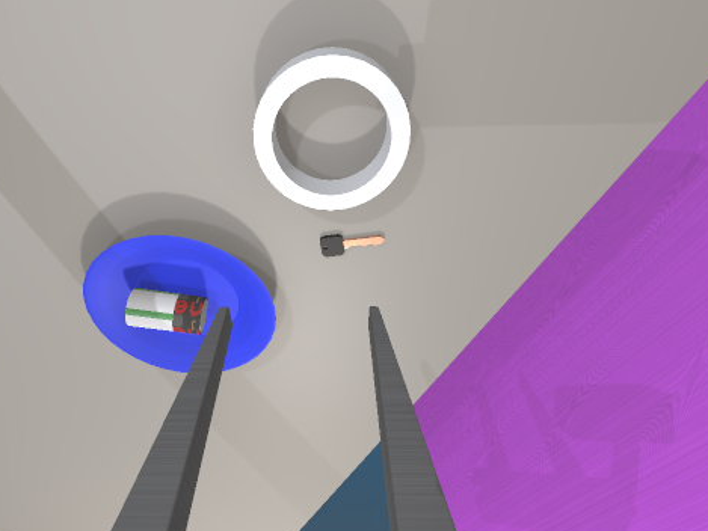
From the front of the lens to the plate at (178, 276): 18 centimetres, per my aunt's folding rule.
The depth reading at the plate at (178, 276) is 18 centimetres.
